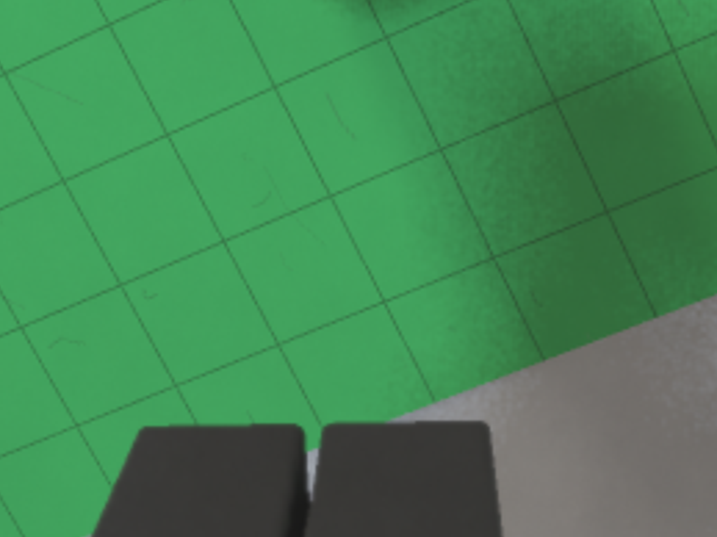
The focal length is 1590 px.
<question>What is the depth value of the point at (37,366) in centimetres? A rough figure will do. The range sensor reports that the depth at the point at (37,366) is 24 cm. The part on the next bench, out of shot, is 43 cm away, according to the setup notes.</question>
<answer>24 cm</answer>
